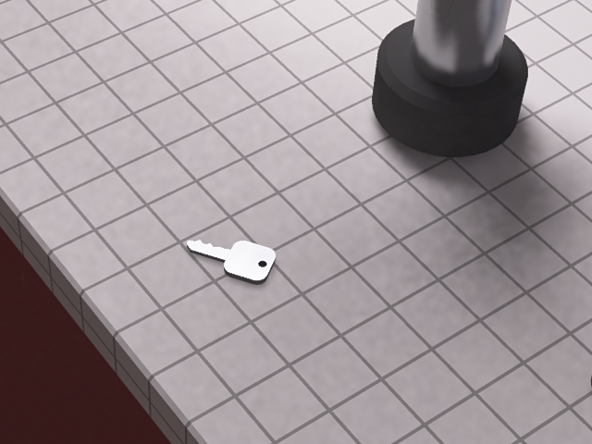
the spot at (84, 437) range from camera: 158.1 centimetres
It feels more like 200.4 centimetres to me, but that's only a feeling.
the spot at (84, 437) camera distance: 158.1 centimetres
